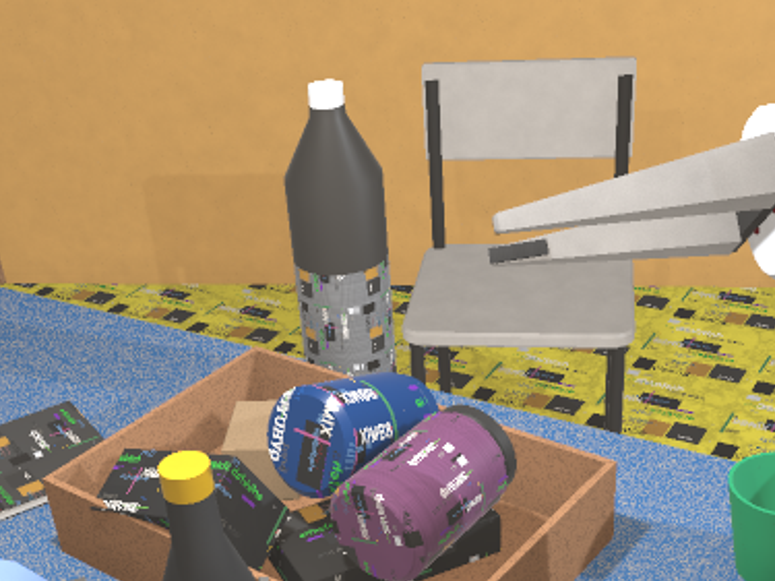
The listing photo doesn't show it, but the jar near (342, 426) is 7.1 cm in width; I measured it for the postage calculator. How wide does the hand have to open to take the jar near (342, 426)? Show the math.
Physical size = 7.1 cm (as stated)
There's nothing to calculate: the width is 7.1 cm.
